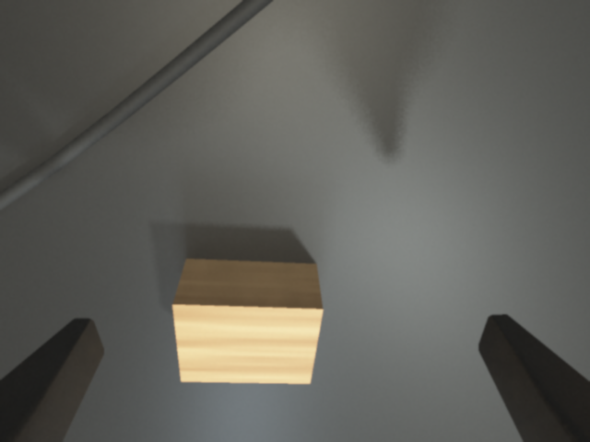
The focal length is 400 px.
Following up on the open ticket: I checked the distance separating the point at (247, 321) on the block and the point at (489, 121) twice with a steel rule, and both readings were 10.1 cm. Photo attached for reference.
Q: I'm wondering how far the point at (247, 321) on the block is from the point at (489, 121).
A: 10.1 cm
